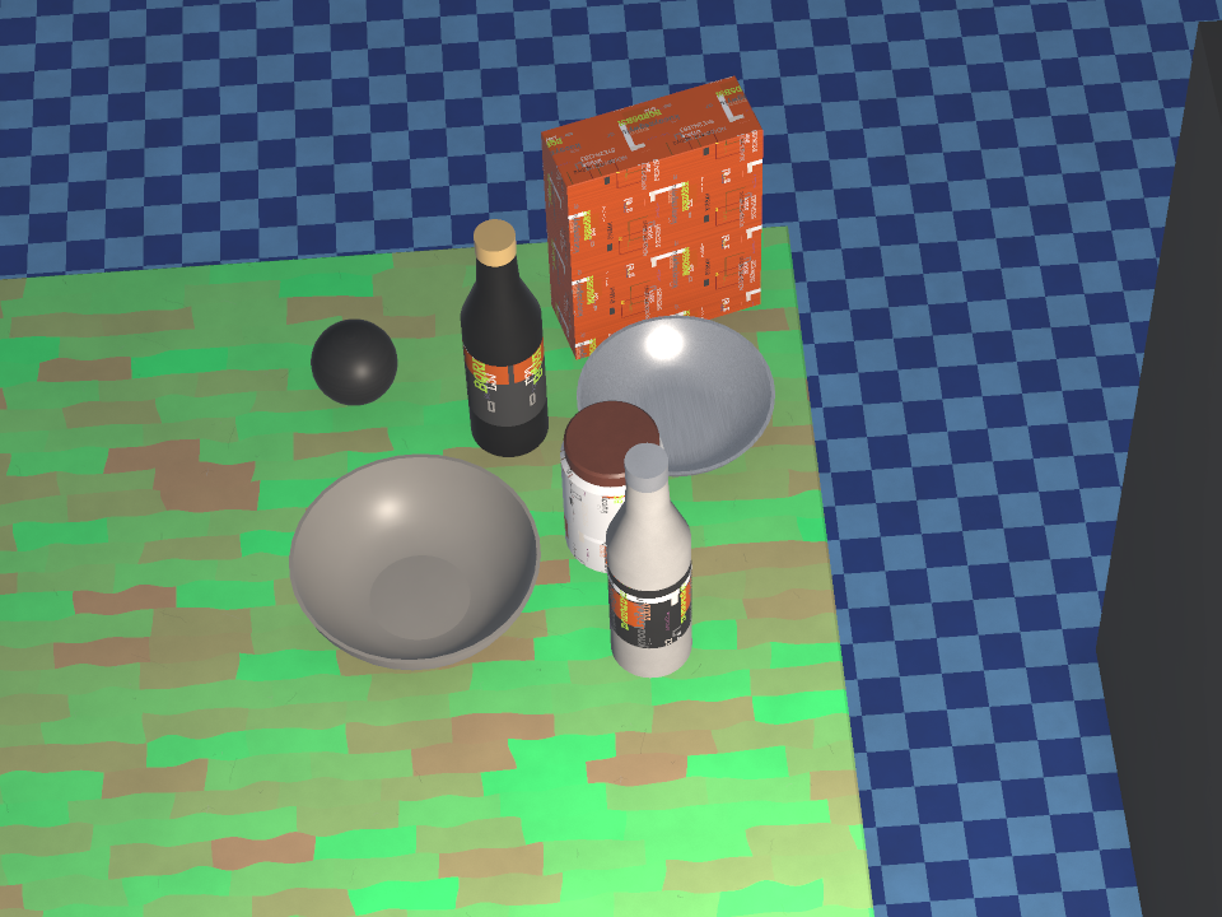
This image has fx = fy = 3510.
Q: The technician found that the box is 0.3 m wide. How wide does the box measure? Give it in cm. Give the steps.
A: Actual span = 30.0 cm (from the question)
No estimate is needed, so the answer is 30.0 cm.
